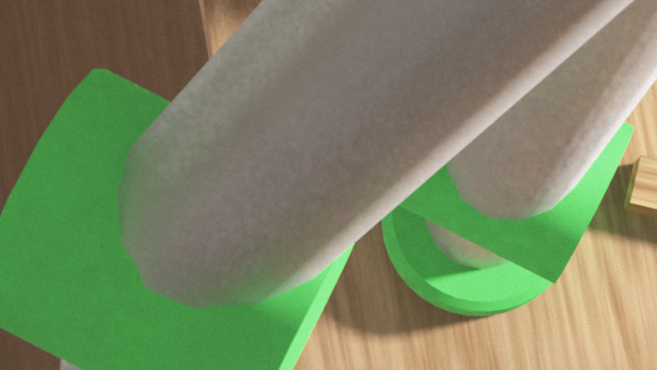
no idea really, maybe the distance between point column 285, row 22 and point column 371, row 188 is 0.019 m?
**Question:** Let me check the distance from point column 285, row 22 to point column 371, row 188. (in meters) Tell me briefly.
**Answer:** approx 0.041 m

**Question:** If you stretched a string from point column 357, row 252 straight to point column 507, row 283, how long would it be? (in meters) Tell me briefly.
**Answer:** Somewhere around 0.078 m.

